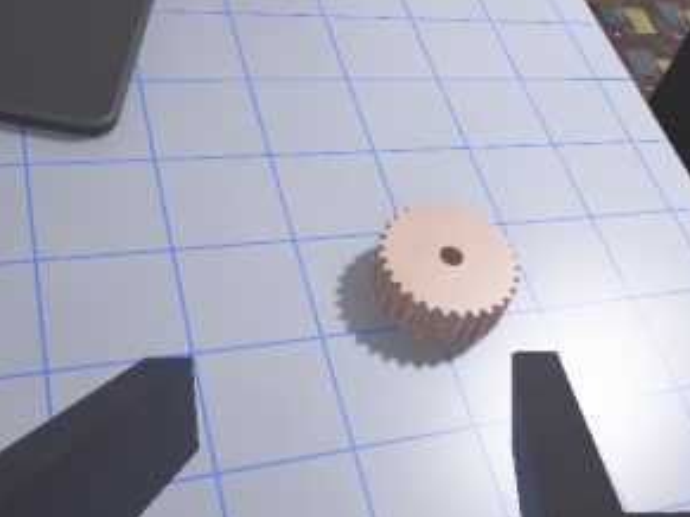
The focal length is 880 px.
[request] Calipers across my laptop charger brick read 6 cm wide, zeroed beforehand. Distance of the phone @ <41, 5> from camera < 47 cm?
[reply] Yes.
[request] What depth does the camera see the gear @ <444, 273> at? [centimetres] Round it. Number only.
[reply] 29
